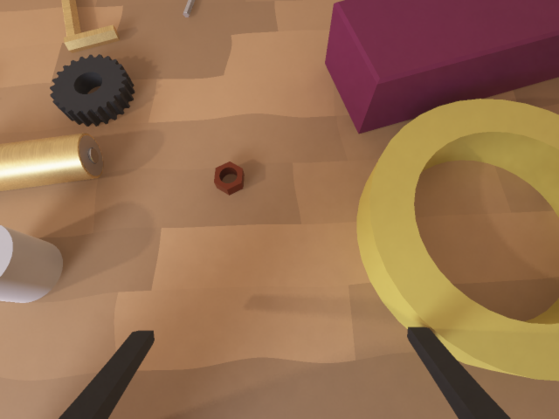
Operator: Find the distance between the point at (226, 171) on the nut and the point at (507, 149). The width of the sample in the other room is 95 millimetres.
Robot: 128 millimetres
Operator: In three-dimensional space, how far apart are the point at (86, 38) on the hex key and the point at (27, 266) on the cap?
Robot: 133 millimetres
